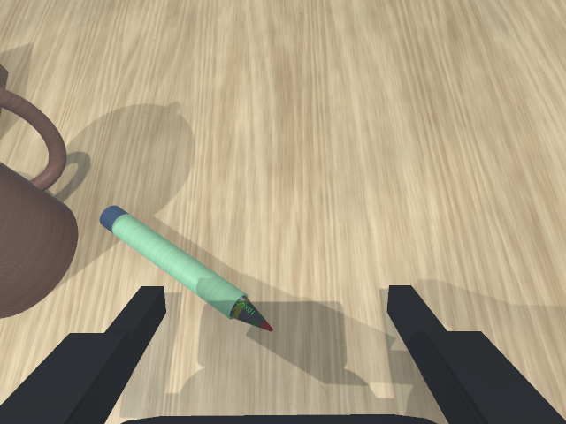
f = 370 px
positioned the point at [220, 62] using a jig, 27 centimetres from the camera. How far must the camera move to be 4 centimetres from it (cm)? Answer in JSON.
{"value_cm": 23}

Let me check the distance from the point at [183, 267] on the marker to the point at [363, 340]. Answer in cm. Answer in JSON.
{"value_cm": 9}

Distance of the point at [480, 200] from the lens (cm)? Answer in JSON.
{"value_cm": 19}

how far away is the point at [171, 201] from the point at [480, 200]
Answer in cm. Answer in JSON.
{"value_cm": 17}

